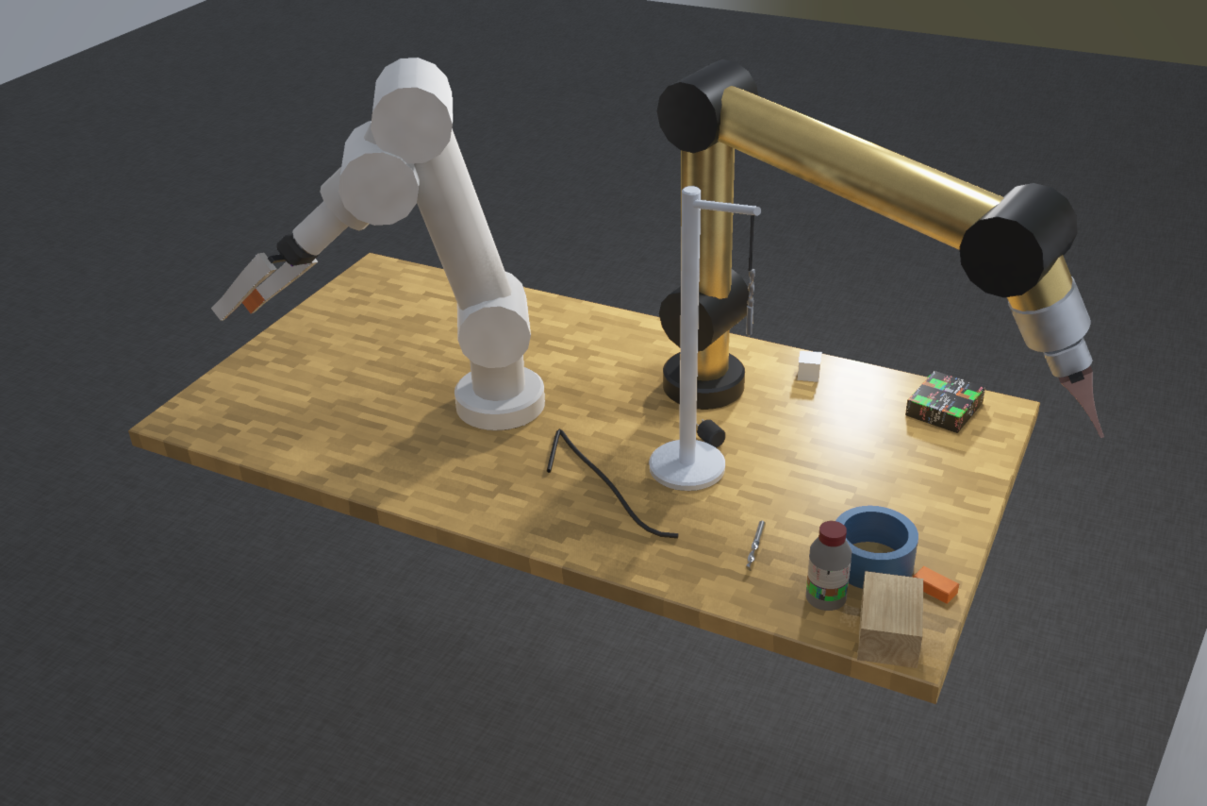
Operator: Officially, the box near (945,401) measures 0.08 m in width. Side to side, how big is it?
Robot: 0.08 m
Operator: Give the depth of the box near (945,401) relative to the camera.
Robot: 1.66 m
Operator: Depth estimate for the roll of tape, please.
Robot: 1.46 m
